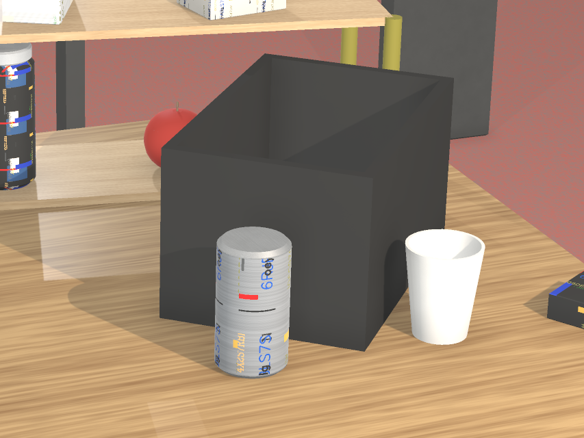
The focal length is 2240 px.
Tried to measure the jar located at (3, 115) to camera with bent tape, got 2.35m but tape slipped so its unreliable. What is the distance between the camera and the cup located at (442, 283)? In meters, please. 2.03m
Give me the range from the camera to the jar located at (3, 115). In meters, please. 2.32m
